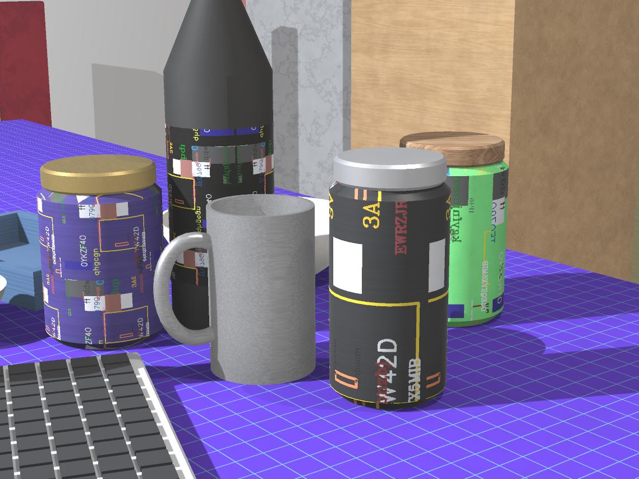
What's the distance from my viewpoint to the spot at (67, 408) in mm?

620

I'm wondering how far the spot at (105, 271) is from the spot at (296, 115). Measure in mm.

3717

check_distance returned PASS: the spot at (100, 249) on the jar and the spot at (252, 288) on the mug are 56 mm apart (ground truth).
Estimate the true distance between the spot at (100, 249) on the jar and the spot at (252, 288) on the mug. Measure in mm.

56

